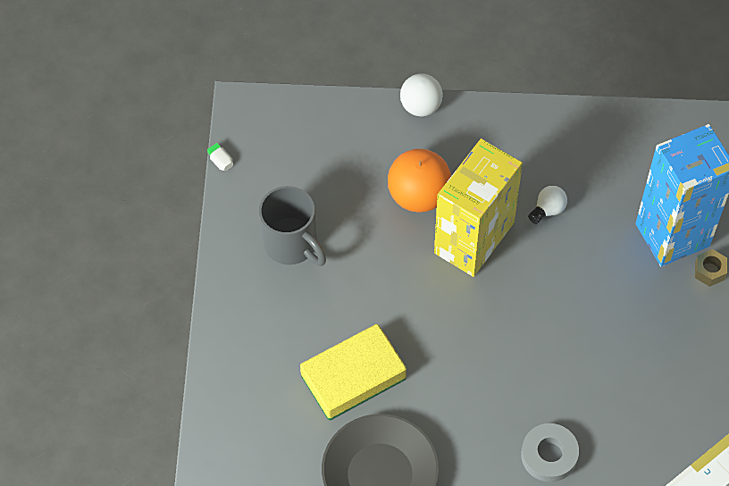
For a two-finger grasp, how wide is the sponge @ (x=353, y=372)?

About 8 cm

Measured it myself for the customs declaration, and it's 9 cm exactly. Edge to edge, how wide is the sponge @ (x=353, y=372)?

9 cm

